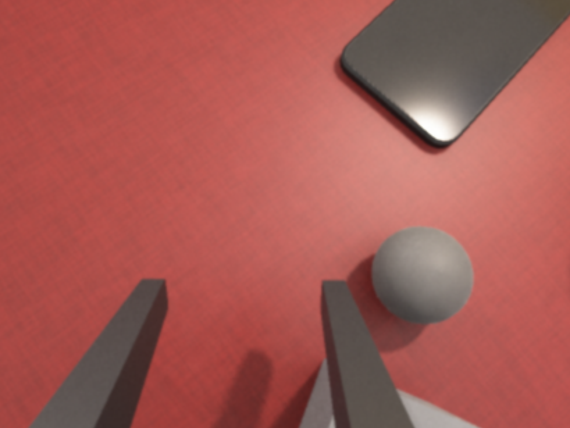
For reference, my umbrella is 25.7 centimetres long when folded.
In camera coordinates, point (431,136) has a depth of 20.7 centimetres.
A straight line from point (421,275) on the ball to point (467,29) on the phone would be 14 centimetres long.
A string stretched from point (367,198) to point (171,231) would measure 9.3 centimetres.
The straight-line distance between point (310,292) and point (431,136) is 9.4 centimetres.
